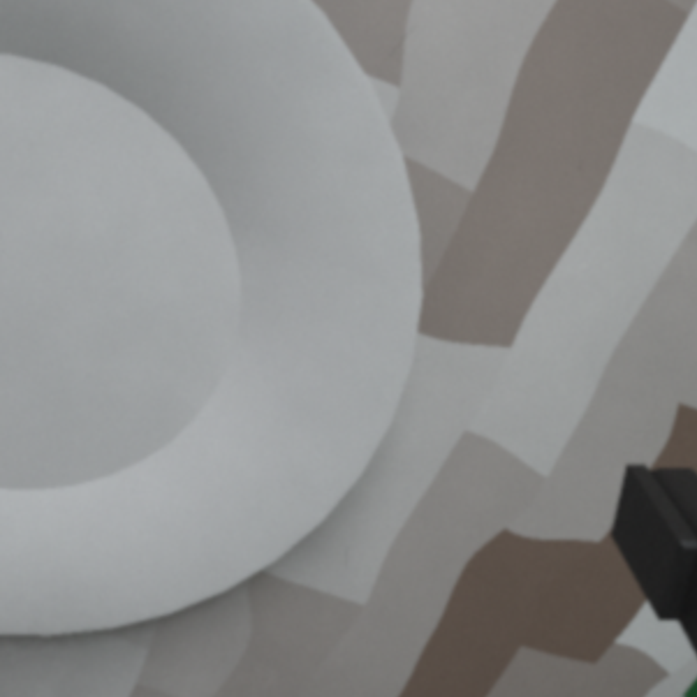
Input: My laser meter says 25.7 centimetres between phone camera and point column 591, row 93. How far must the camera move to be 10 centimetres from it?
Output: 15.7 centimetres
